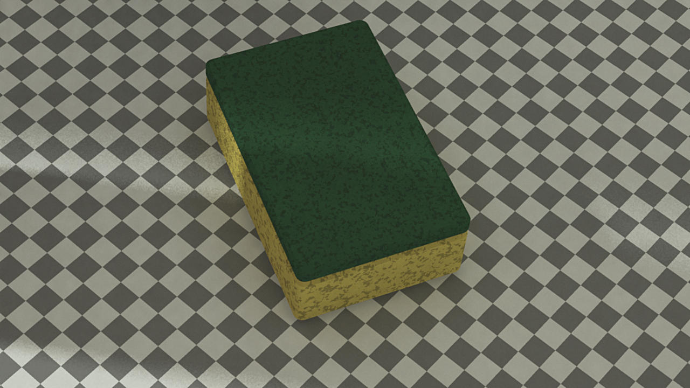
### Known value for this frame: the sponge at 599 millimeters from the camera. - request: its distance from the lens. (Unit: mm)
599 millimeters

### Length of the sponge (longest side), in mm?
114 millimeters

